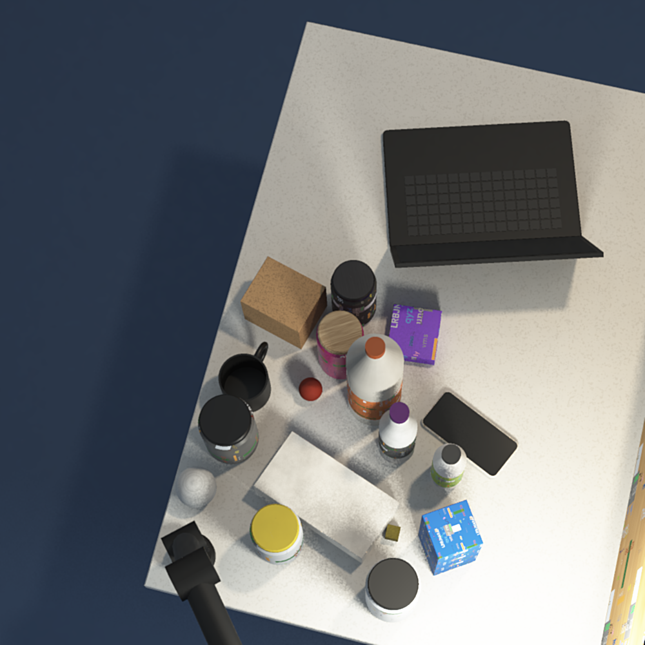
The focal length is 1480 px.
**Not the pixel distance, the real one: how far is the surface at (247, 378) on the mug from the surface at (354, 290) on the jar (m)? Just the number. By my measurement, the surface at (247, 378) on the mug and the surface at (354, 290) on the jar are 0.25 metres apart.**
0.25

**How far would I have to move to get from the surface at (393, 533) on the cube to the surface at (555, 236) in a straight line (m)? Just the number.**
0.58

